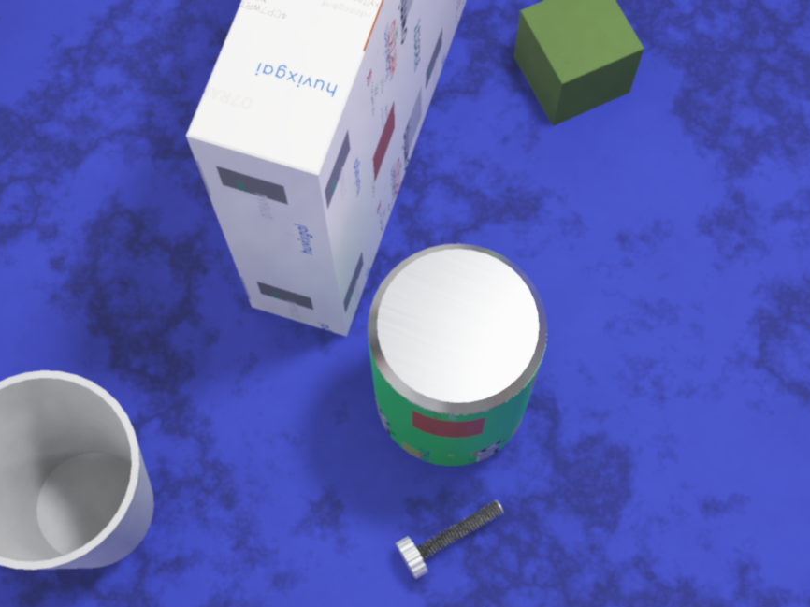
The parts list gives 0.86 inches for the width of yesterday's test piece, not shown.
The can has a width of 2.8 inches.
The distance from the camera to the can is 20.4 inches.
